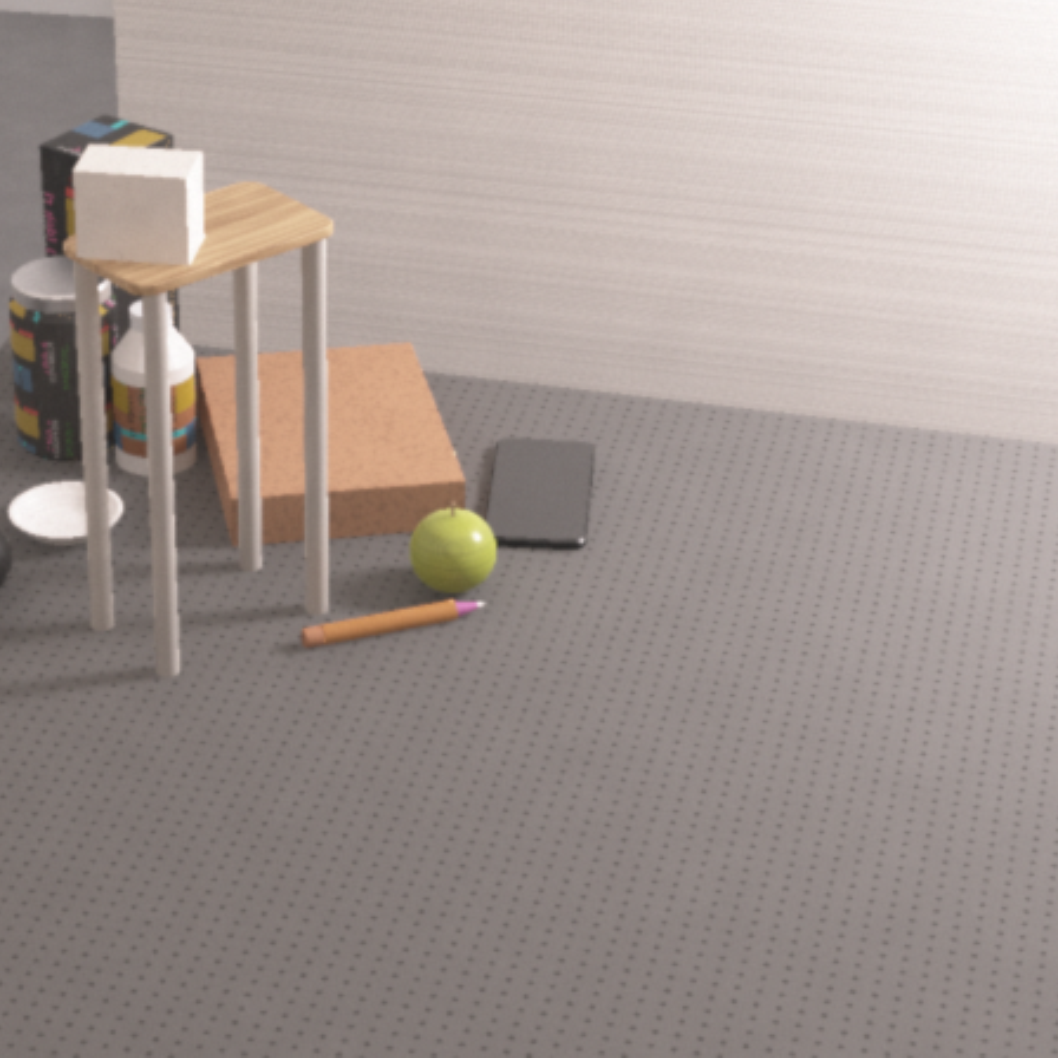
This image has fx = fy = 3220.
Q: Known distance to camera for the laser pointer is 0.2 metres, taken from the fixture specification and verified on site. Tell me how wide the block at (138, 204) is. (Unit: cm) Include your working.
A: Distance ≈ 200.9 cm
Edge pixels: (77, 201), (202, 208)
Apparent size = sqrt((202 - 77)^2 + (208 - 201)^2) = 125 px
Physical size = distance * apparent size / focal length = 200.9 * 125 / 3220 = 7.8 cm
